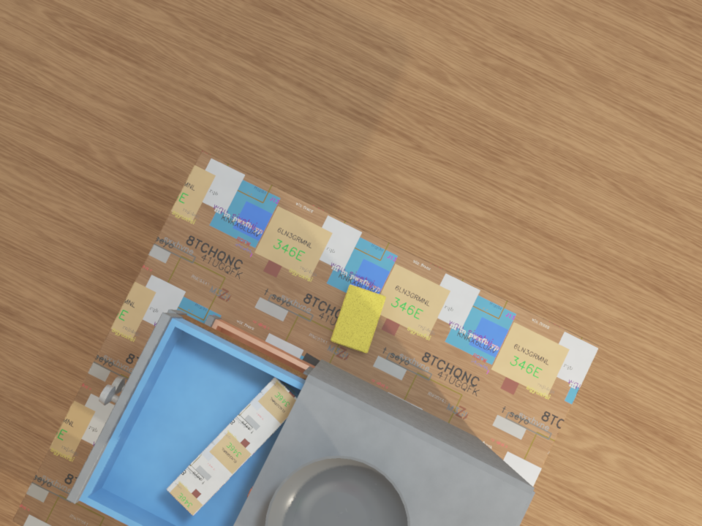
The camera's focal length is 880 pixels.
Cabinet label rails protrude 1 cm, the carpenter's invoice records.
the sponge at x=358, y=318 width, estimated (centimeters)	7
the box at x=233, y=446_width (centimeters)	5
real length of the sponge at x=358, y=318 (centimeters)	11
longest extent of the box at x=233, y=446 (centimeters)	20
